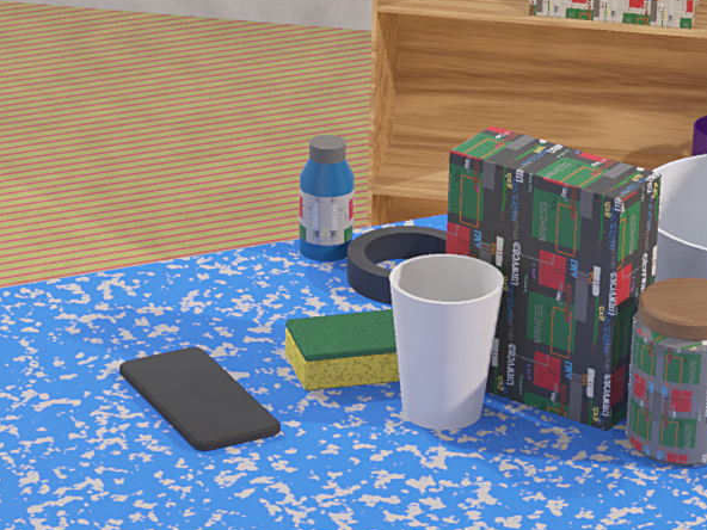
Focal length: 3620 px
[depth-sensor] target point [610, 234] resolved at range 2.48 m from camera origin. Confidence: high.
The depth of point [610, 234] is 2.48 m.
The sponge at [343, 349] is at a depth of 2.59 m.
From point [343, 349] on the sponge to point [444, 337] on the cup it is 0.11 m.
